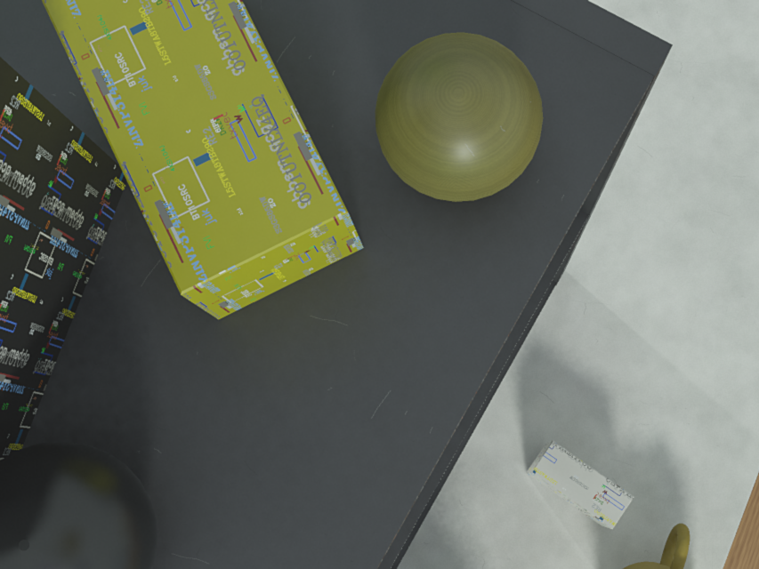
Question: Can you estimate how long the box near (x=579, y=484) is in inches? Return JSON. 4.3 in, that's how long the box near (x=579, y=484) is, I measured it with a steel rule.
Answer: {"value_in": 4.3}

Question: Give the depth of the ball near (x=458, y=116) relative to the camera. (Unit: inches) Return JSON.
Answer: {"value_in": 25.3}

